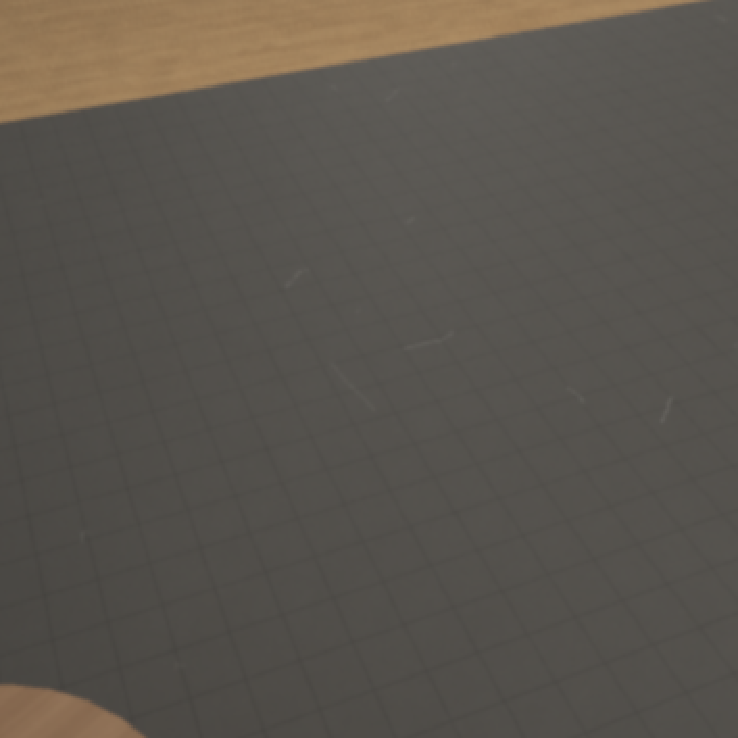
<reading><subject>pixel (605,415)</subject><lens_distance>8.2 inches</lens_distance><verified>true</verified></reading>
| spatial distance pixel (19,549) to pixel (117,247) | 3.8 inches |
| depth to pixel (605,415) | 8.2 inches |
